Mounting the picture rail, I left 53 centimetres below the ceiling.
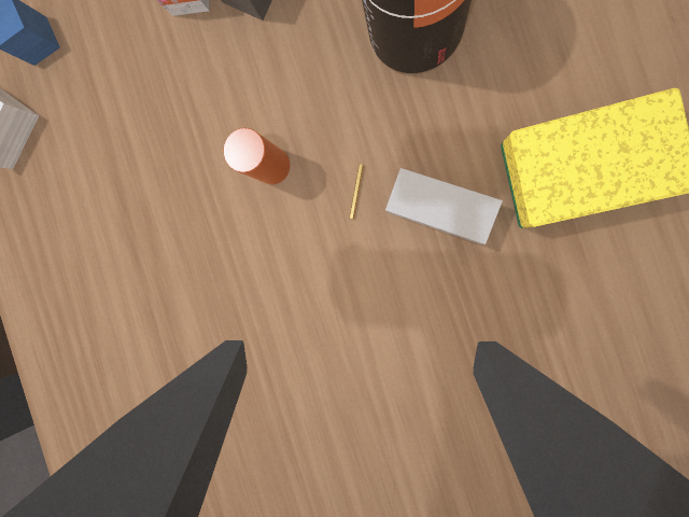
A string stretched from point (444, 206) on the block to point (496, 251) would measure 6 centimetres.
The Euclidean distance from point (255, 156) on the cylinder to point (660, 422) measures 35 centimetres.
